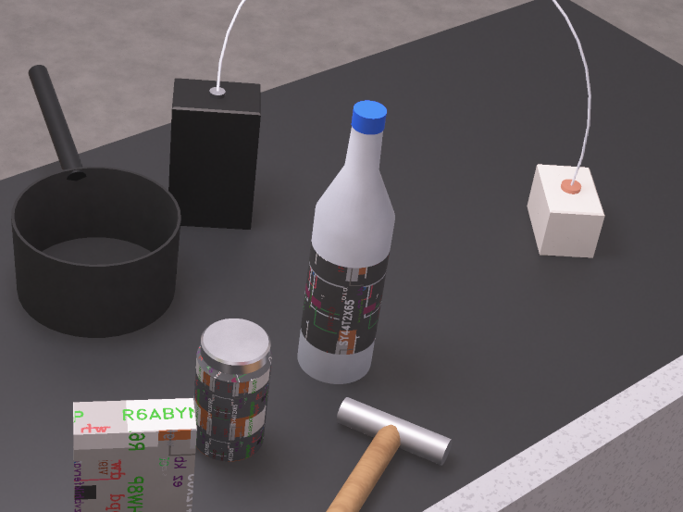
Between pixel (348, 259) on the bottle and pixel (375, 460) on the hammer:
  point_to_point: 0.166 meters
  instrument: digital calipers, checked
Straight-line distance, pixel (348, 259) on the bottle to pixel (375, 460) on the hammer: 0.166 meters.
